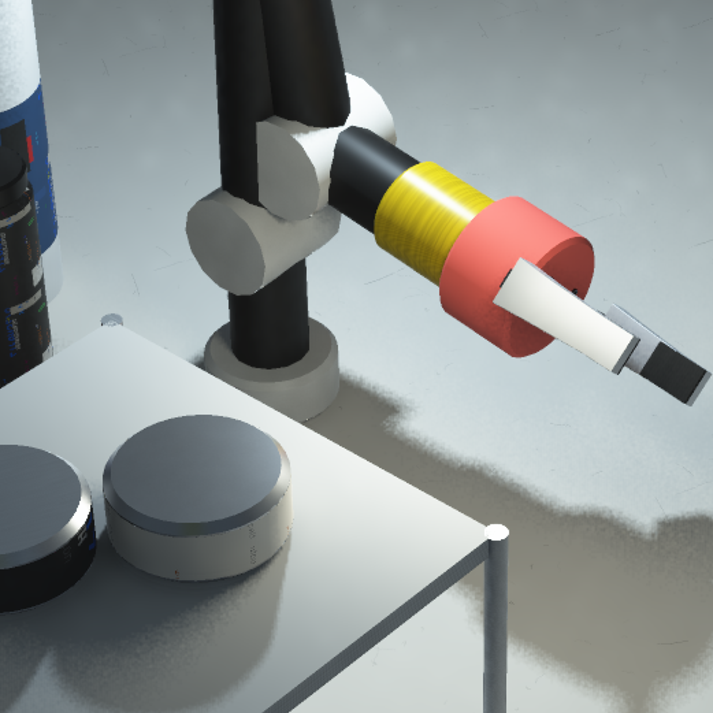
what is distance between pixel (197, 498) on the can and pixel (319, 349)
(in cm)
47 cm
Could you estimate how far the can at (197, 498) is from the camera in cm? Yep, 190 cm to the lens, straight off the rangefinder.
190 cm
